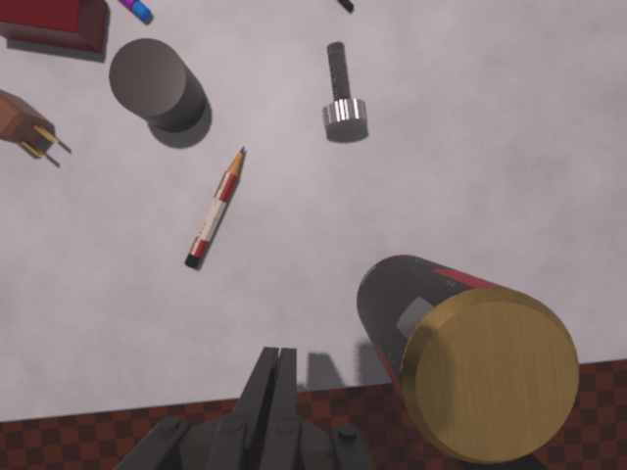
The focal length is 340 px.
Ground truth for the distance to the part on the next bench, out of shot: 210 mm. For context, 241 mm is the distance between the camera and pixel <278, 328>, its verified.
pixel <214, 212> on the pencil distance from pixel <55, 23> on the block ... 146 mm
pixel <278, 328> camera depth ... 241 mm
